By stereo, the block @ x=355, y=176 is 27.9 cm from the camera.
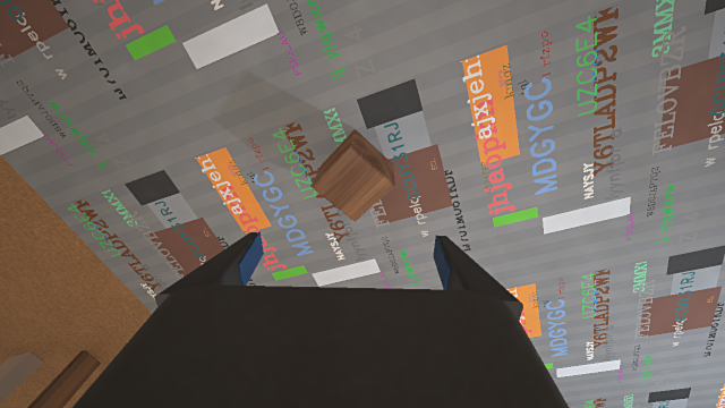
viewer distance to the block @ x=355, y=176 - 27.9 cm
